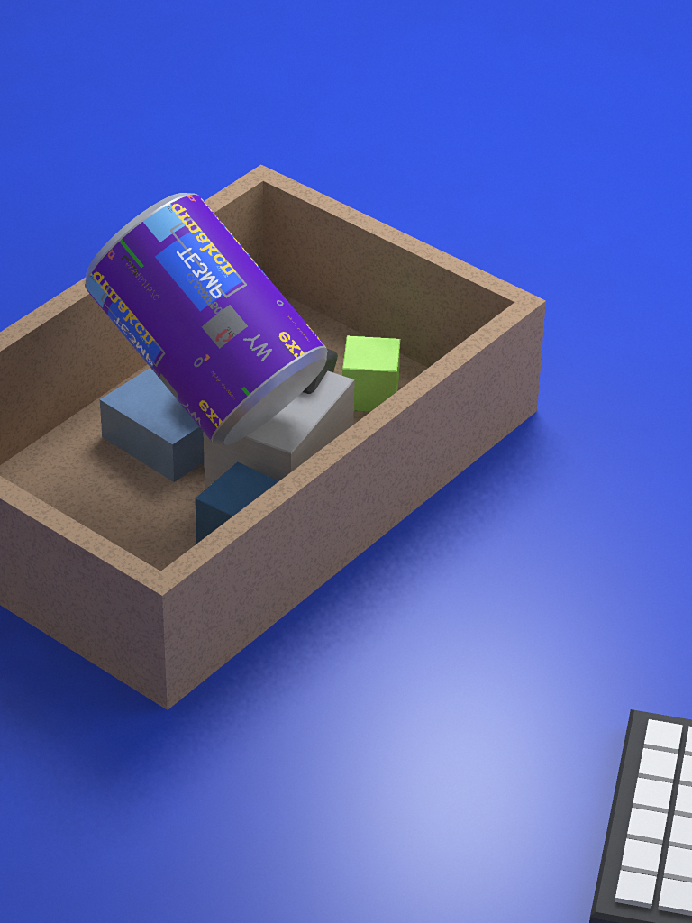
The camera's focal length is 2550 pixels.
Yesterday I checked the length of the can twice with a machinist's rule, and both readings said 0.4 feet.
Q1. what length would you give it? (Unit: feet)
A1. 0.4 feet

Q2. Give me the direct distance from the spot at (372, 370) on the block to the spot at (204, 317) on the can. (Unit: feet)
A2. 0.5 feet

